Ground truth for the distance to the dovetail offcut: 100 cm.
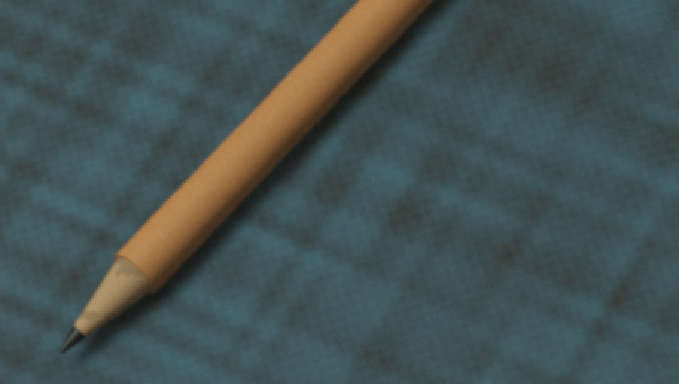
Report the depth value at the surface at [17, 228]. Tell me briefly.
Looks like 65.5 cm.

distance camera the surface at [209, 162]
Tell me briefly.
64.6 cm or so.

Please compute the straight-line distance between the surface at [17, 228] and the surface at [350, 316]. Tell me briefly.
I'd say 5.8 cm.

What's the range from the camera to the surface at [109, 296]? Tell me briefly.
Close to 63.7 cm.

